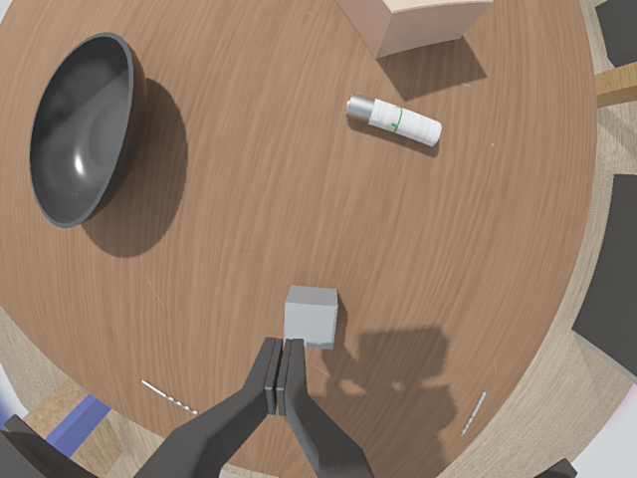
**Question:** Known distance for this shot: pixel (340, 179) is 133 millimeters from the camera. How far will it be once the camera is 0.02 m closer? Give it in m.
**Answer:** 0.113

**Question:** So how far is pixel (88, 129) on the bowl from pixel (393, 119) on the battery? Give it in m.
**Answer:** 0.213

